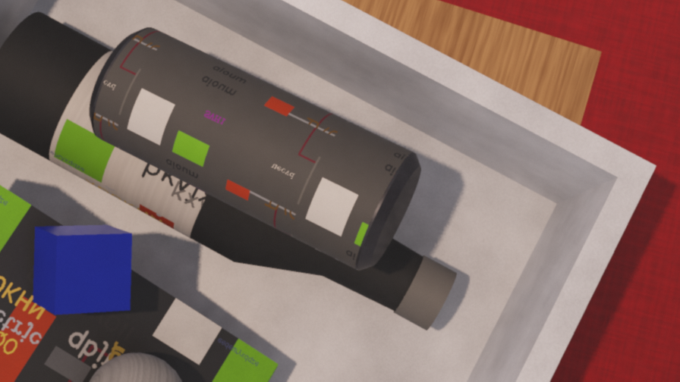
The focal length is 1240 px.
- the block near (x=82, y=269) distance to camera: 49.6 centimeters.
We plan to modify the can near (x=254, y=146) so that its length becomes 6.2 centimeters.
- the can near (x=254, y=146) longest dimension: 13.7 centimeters.
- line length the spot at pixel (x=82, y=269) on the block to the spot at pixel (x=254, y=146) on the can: 8.5 centimeters.
